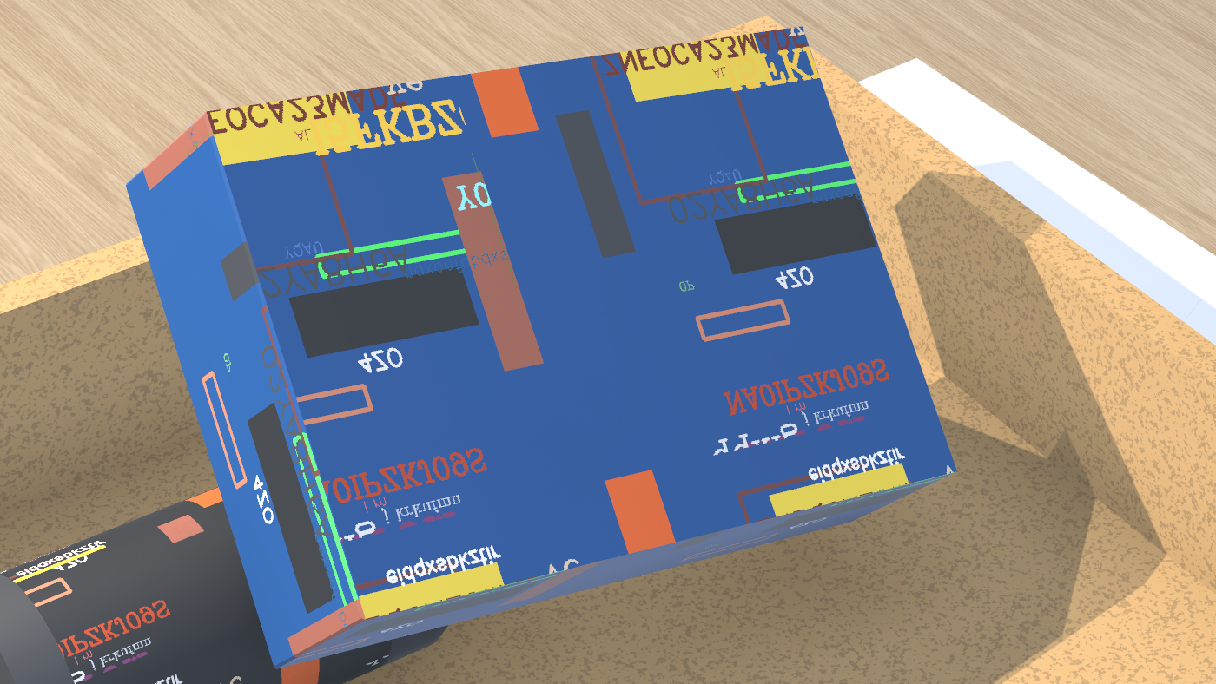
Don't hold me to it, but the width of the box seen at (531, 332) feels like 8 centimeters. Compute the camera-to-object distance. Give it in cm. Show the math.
Physical size: about 15.0 cm
Endpoints: (476, 73), (607, 584)
Size in pixels = sqrt((607 - 476)^2 + (584 - 73)^2) = 528 px
Focal length: about 3300 px
Distance from the camera = focal length * physical size / size in pixels = 3300 * 15.0 / 528 = 93.8 cm
